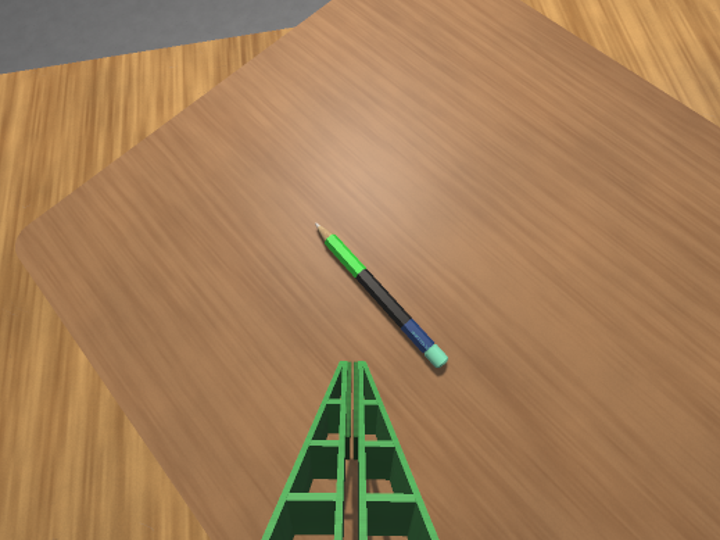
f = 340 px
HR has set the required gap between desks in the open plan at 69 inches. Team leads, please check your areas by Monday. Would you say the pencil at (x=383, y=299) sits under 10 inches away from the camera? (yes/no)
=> Yes.
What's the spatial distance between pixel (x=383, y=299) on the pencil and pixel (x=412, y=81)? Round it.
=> Approx. 6 inches.
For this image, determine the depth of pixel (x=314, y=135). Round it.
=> Approx. 8 inches.
